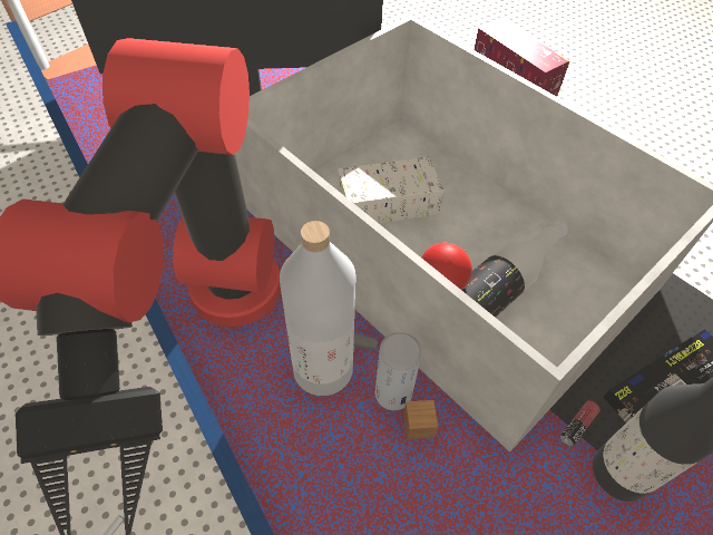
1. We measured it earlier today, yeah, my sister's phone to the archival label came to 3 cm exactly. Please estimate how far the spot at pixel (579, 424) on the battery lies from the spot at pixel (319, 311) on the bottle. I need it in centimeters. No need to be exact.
Just about 41 cm.
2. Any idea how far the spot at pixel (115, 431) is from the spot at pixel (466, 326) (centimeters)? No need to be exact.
About 39 cm, straight-line.
